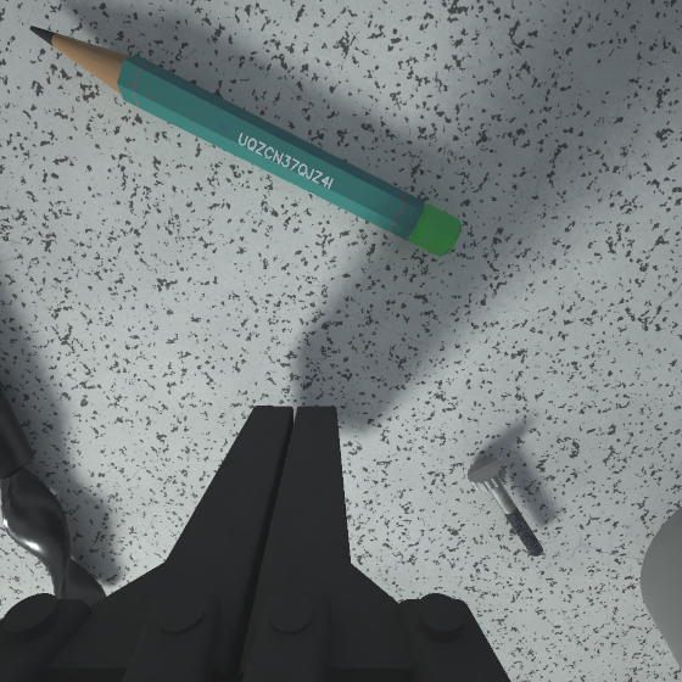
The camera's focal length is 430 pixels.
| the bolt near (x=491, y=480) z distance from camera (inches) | 4.2 |
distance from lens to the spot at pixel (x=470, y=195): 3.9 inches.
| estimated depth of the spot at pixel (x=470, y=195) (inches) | 3.9 |
